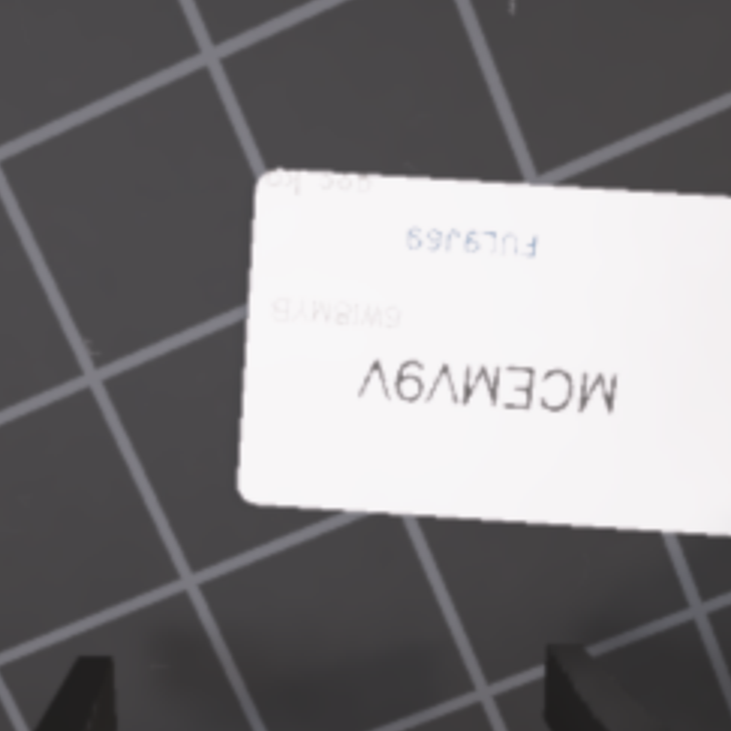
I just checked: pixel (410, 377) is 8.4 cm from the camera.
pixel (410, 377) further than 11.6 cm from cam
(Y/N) N.
